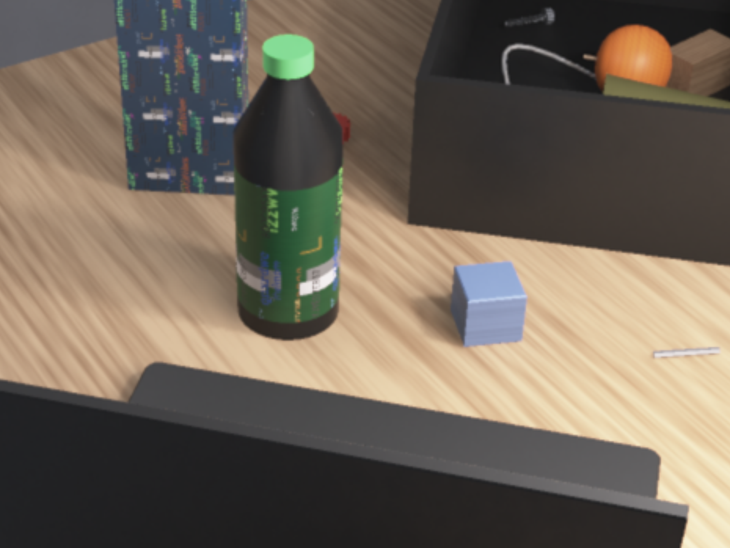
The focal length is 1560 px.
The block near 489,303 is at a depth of 100.1 centimeters.
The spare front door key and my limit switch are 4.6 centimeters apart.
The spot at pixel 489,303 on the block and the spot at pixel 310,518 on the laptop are 34.4 centimeters apart.
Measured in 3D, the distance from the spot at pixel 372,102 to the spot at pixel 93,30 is 166.4 centimeters.
